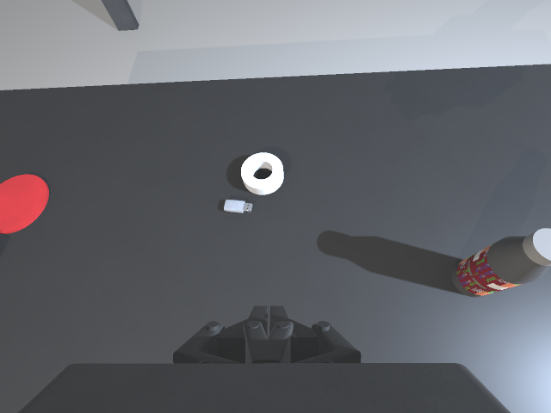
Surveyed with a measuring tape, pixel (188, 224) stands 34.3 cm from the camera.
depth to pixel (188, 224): 34.3 cm.
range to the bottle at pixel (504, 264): 22.3 cm.
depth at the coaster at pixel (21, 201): 37 cm.
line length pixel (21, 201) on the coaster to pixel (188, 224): 21.5 cm.
